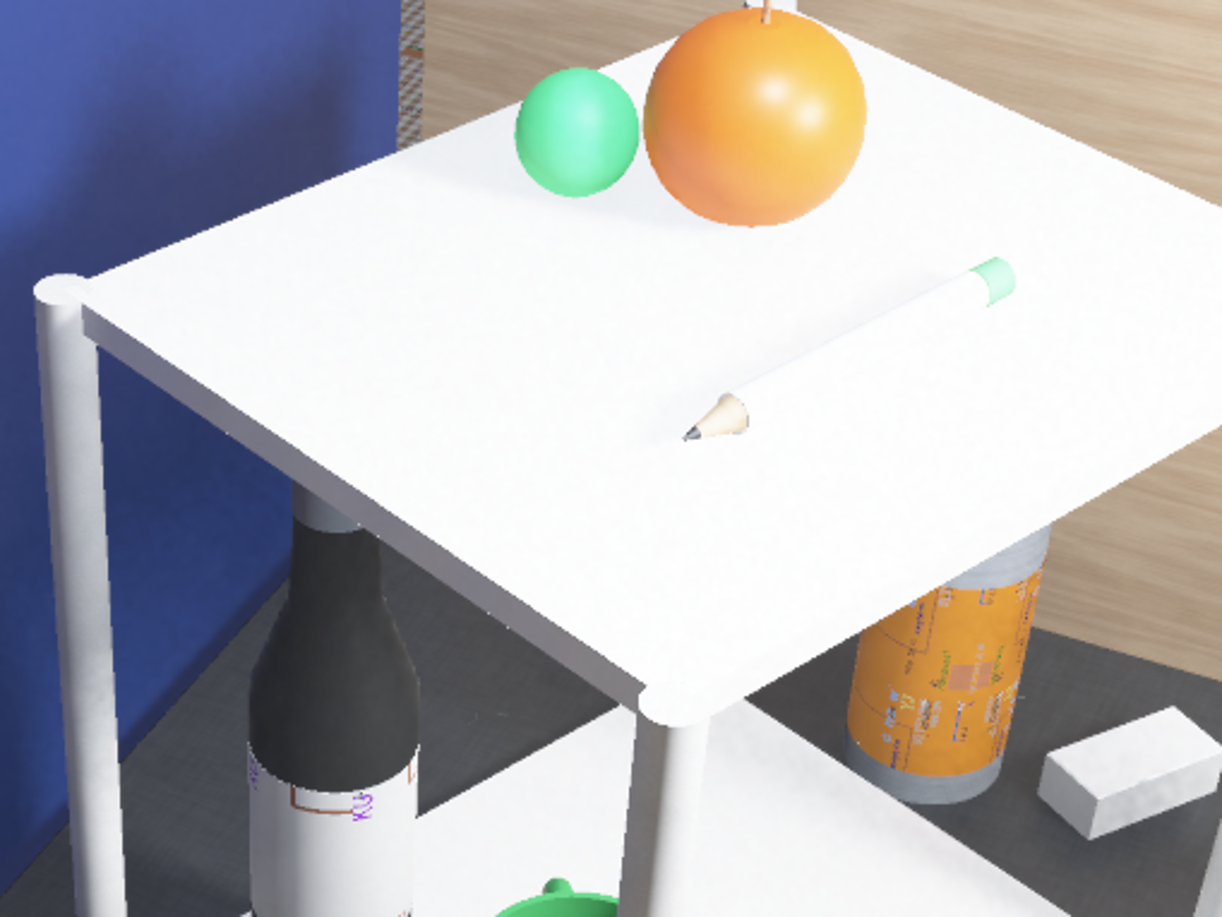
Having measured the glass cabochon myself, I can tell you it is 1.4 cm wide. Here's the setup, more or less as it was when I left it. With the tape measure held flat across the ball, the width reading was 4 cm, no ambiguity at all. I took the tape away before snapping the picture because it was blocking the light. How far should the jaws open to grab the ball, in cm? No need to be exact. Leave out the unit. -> 4
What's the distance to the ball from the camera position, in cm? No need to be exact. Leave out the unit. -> 94
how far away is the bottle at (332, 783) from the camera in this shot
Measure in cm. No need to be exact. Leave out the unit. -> 104
